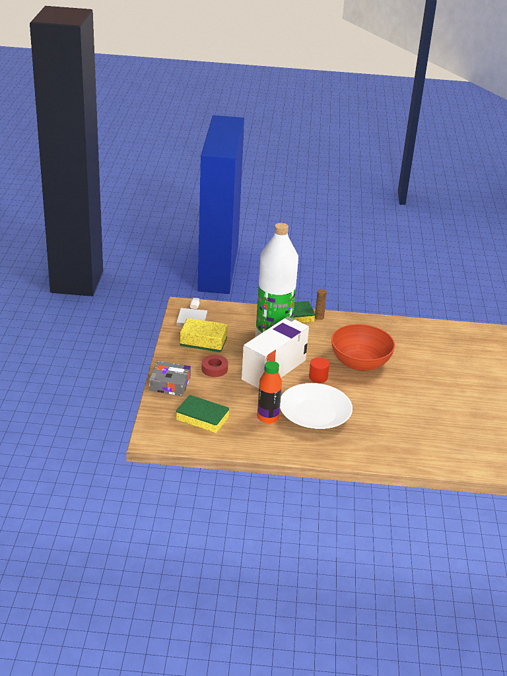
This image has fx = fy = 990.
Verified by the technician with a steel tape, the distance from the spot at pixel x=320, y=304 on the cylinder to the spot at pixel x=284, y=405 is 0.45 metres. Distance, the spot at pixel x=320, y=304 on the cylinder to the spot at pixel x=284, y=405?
0.45 metres

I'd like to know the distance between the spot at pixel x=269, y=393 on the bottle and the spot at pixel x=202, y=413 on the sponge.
About 0.17 metres

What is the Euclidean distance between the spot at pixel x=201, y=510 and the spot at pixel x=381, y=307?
About 1.64 metres

